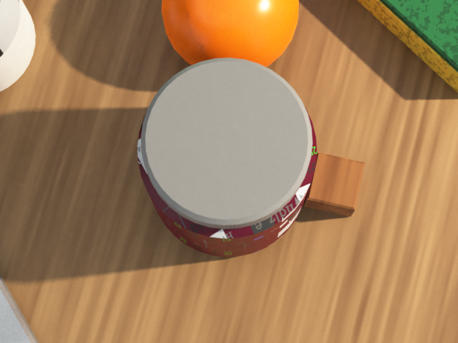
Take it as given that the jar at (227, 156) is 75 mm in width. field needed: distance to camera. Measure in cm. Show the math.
True span = 7.5 cm (from the question)
Endpoints: (140, 128), (309, 184)
Apparent span = √((309 - 140)² + (184 - 128)²) = 178 px
Focal length ≈ 1110 px
Depth = focal length · true span / apparent span = 1110 · 7.5 / 178 = 46.8 cm
